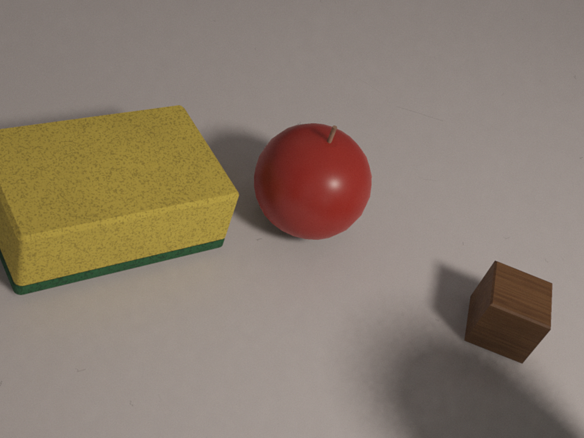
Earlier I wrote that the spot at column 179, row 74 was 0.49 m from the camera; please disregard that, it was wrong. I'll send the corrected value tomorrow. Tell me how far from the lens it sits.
Somewhere near 0.534 m.
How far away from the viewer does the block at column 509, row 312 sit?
Roughly 0.42 m.
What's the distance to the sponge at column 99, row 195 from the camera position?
Maybe 0.388 m.
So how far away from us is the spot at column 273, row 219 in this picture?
0.44 m from the camera.
